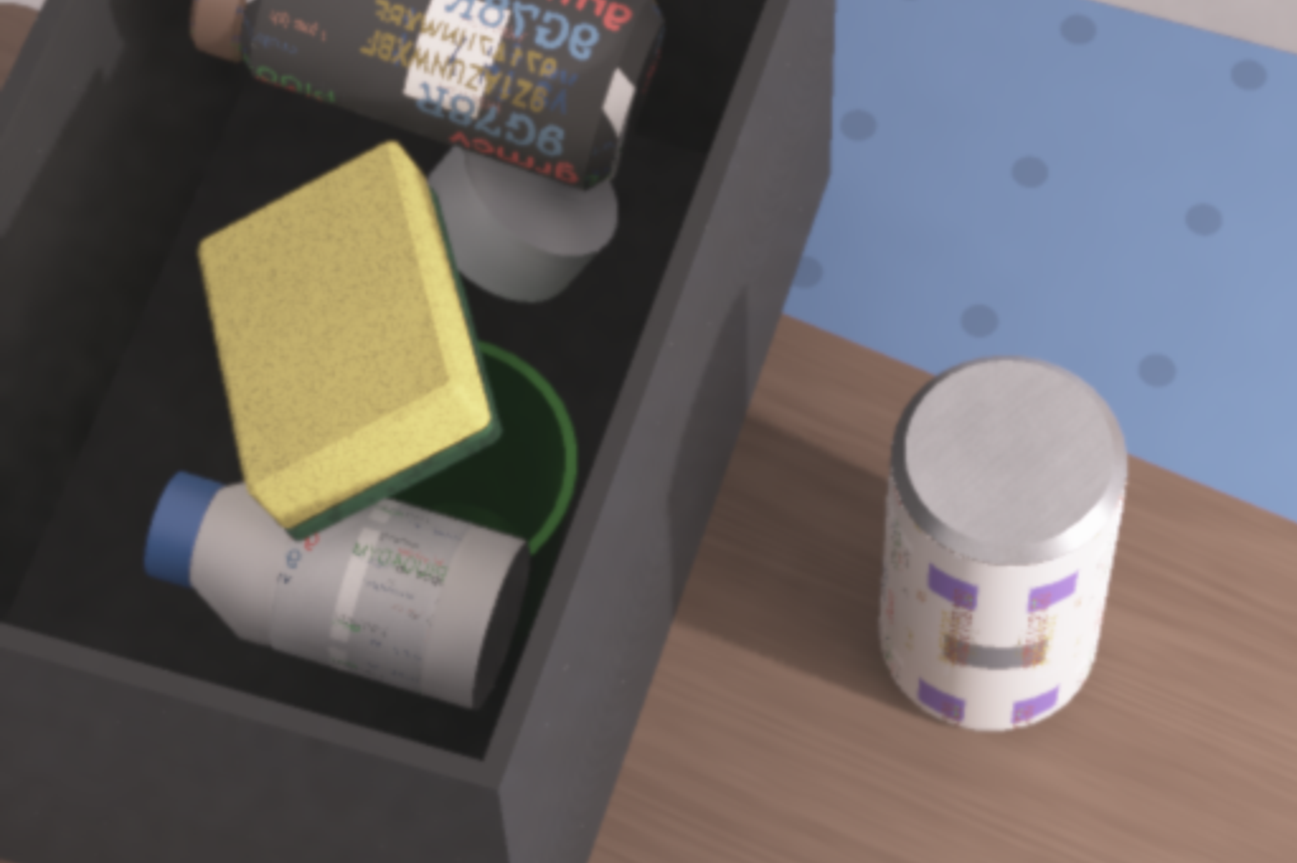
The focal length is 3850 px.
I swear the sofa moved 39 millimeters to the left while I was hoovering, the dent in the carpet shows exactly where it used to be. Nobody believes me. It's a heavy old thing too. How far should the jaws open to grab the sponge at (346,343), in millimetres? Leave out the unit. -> 69
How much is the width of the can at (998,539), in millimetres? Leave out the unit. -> 63
